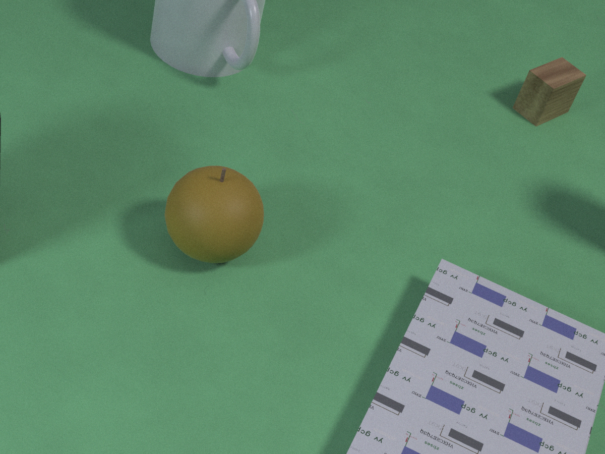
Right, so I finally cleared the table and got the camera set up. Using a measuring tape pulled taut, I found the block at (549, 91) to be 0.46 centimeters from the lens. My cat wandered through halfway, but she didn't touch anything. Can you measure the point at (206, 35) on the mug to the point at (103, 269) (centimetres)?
That's roughly 23.6 centimeters.

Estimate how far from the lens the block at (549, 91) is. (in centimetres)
It looks closer to 87.3 centimeters, so I'd double-check that 0.46 centimeters.

